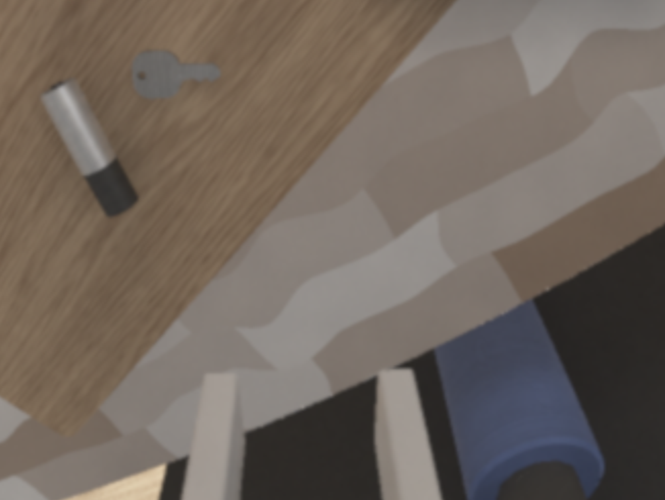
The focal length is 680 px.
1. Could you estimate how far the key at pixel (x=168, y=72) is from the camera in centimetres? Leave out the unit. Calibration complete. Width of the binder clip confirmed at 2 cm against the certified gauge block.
28.4
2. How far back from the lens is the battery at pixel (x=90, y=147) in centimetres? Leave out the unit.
28.6
